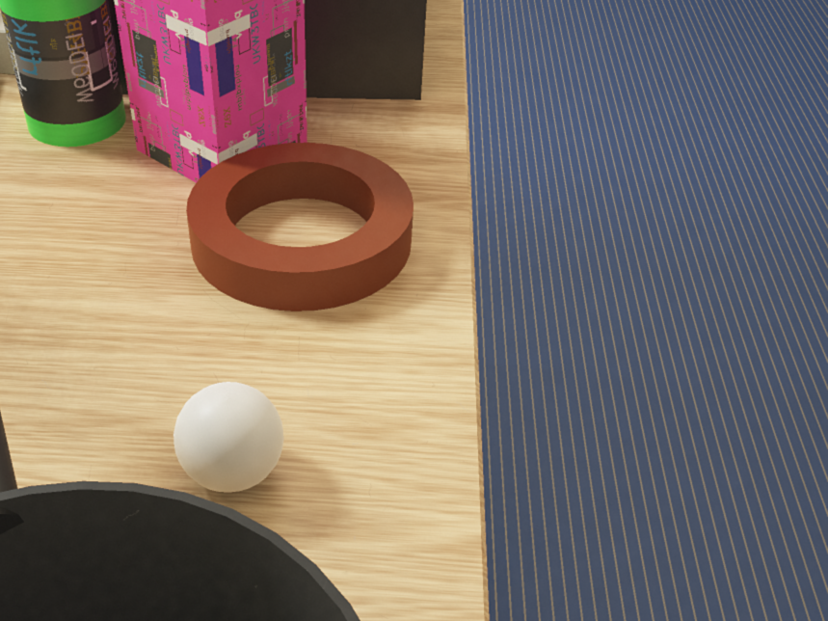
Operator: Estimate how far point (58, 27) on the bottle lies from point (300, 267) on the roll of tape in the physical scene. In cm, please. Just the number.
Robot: 20.6
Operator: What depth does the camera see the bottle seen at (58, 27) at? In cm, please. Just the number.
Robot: 55.2
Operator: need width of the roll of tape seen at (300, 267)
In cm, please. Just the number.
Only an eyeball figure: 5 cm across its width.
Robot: 11
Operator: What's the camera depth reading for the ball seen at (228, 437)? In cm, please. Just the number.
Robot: 37.6
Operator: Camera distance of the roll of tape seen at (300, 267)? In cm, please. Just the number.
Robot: 47.4
